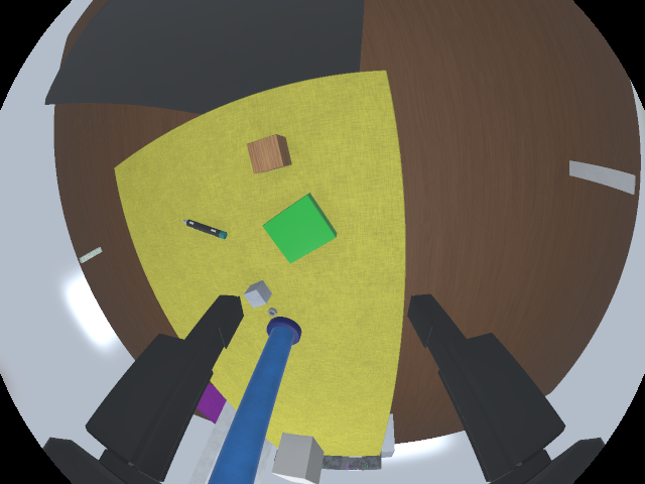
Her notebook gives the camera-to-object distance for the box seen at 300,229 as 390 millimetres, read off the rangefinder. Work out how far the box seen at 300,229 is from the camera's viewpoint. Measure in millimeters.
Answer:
390
